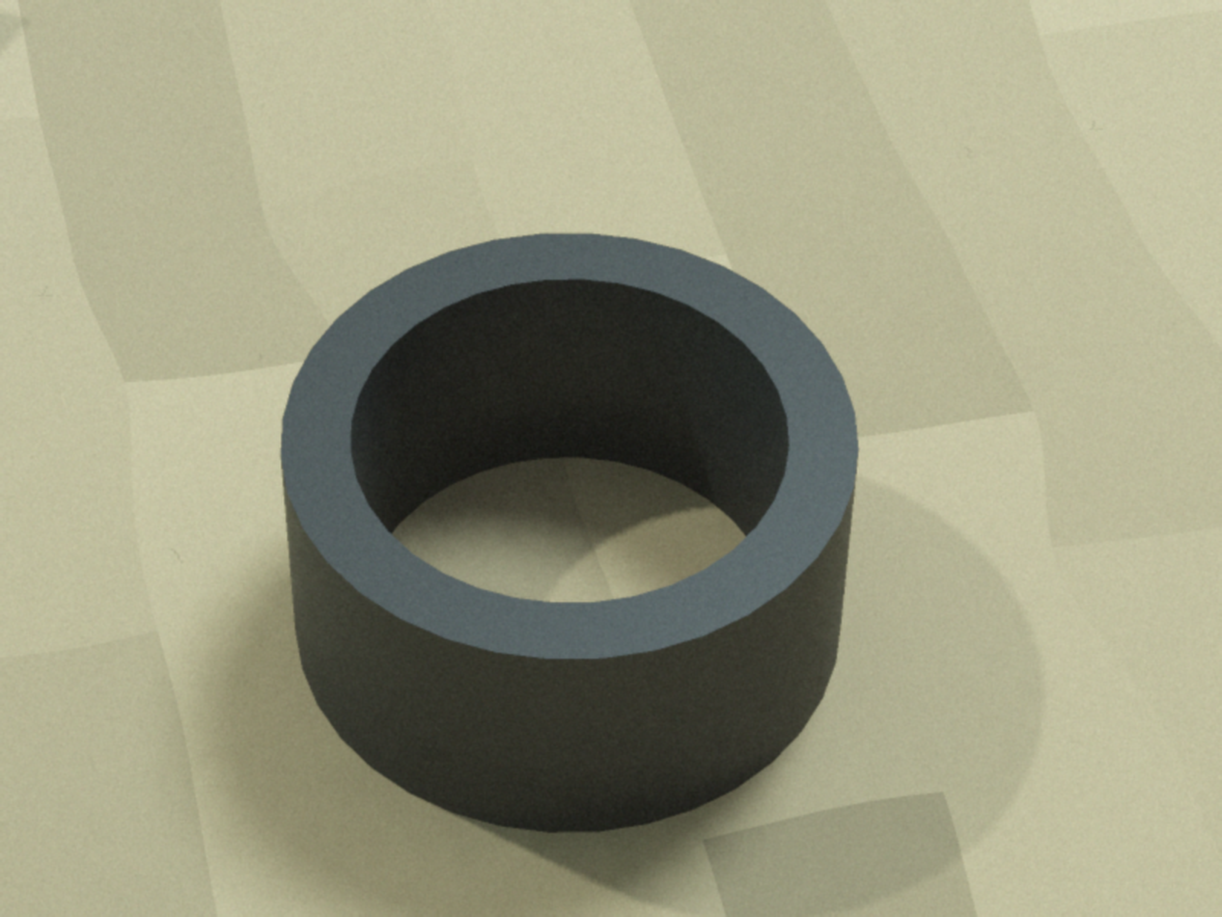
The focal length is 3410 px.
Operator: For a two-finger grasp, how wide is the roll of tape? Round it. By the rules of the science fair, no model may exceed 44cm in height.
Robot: 10cm
